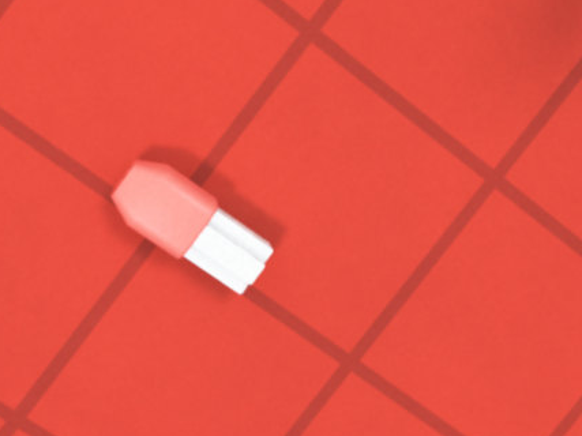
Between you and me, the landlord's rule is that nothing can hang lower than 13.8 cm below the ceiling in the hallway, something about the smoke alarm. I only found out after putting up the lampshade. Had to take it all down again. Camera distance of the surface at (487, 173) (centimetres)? 25 cm
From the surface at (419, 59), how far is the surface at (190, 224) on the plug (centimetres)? 6.1 cm
